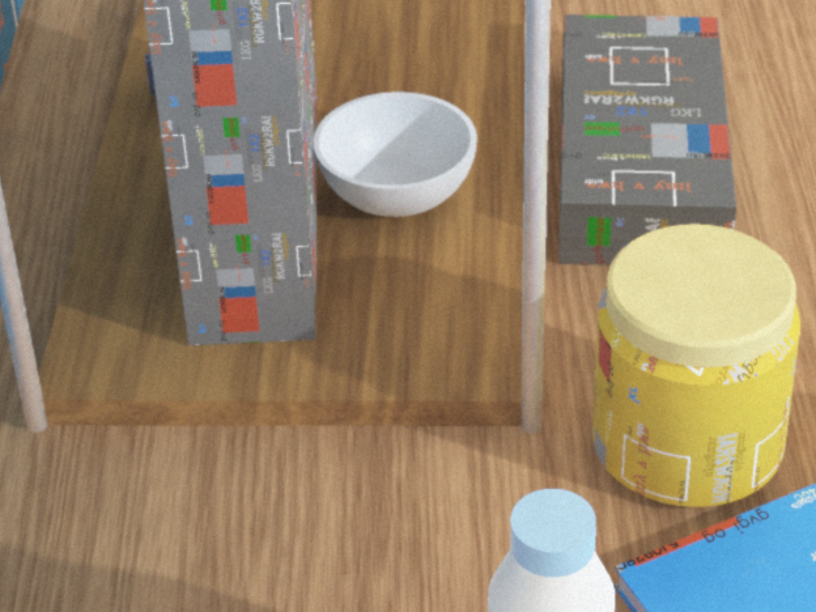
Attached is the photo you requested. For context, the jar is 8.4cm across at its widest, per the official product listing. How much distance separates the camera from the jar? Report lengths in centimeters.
80.6cm

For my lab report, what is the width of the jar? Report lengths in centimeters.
8.4cm

